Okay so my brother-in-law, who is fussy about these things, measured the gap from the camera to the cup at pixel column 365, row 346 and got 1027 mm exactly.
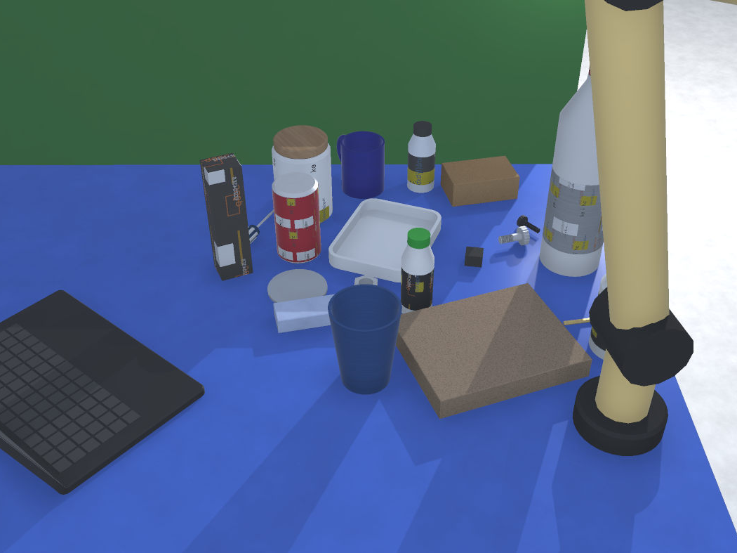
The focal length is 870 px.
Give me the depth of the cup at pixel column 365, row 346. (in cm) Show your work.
Depth ≈ 102.7 cm (your figure)
No estimate is needed, so the answer is 102.7 cm.
